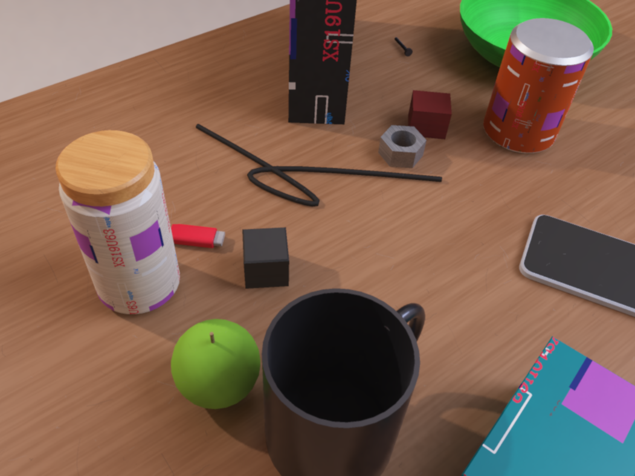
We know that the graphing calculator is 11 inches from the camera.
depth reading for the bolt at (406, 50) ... 29 inches
